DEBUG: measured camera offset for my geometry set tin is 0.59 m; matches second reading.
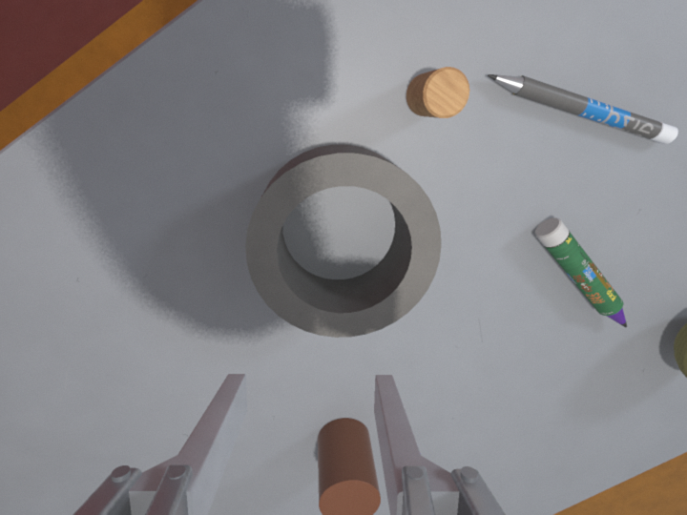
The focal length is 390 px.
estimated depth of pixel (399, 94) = 0.23 m
